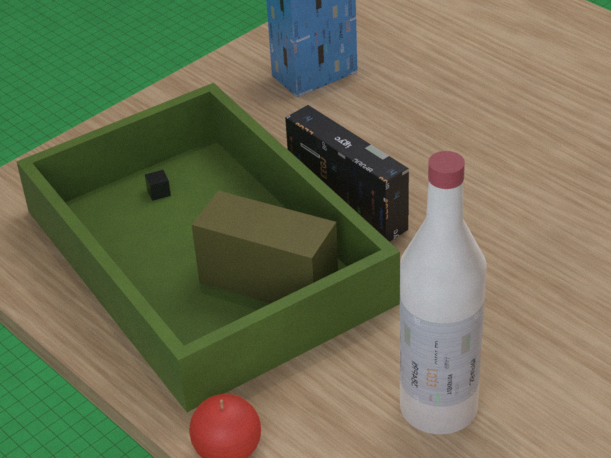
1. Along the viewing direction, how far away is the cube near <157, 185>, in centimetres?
151.5
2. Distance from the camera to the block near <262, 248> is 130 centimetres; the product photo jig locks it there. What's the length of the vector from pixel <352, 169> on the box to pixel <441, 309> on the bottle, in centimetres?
32.6
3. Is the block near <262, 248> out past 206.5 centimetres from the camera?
No.
